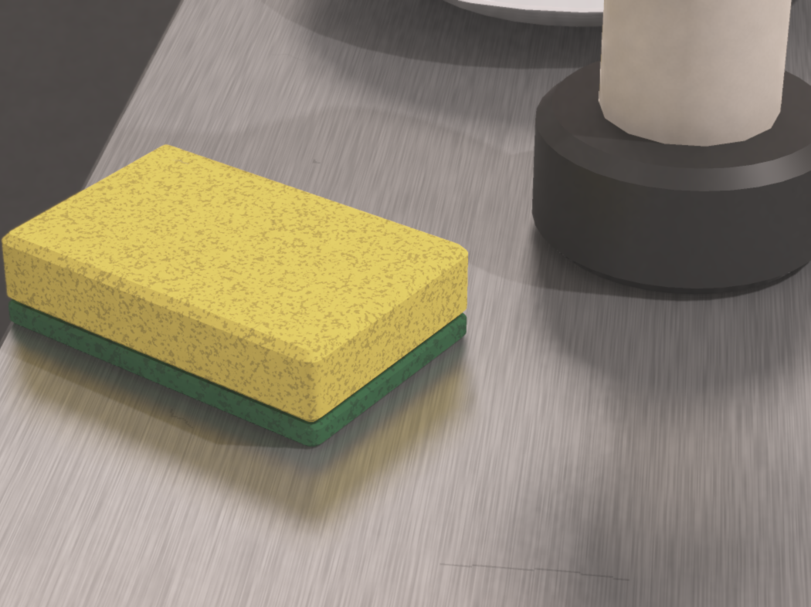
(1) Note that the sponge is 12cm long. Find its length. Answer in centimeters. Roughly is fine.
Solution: 12cm.
